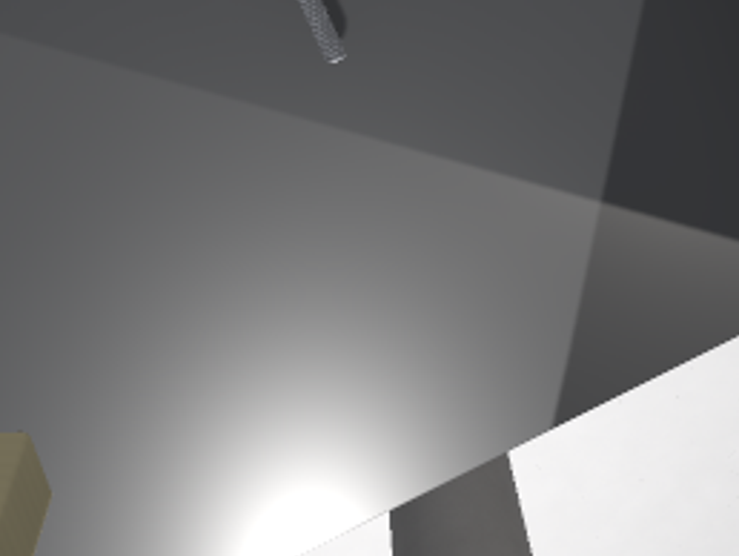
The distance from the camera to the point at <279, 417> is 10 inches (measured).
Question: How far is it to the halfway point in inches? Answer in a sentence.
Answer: Going by the figure you gave, it's 5 inches.

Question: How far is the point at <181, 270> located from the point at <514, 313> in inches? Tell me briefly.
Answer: 3.1 inches

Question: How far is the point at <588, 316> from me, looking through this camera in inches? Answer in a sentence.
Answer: The camera is 9.5 inches from the point at <588, 316>.

